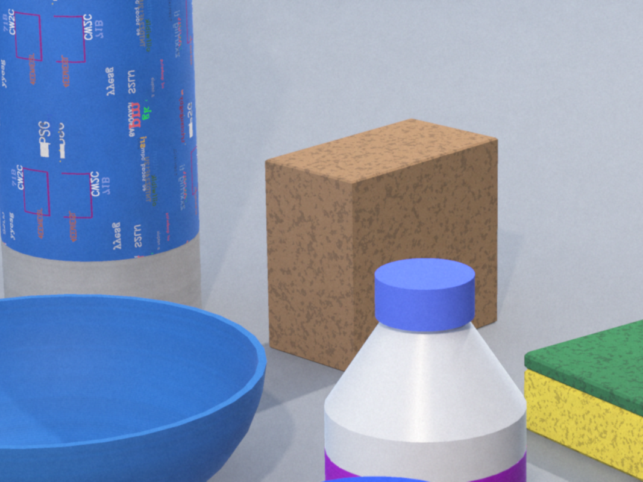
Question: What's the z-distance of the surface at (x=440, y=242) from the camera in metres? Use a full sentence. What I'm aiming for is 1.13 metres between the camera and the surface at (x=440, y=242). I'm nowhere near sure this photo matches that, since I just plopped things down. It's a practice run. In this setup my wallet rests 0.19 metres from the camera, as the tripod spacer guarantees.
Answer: The distance between the lens and the surface at (x=440, y=242) is 1.09 metres.

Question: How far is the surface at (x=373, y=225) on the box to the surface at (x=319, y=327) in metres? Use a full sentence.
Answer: Going straight from the surface at (x=373, y=225) on the box to the surface at (x=319, y=327) covers 0.05 metres.

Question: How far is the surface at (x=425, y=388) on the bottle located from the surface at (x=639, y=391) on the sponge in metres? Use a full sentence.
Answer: Between the surface at (x=425, y=388) on the bottle and the surface at (x=639, y=391) on the sponge, the distance is 0.22 metres.

